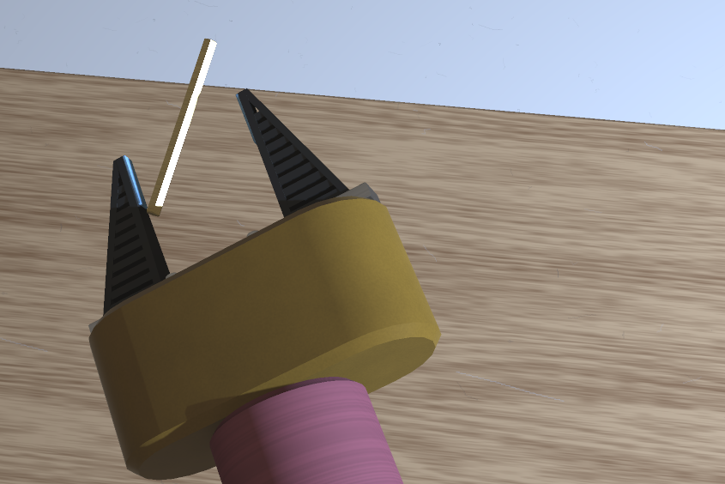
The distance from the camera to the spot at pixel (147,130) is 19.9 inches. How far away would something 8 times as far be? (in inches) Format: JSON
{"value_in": 159.2}

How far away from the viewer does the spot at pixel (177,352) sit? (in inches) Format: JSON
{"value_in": 13.2}

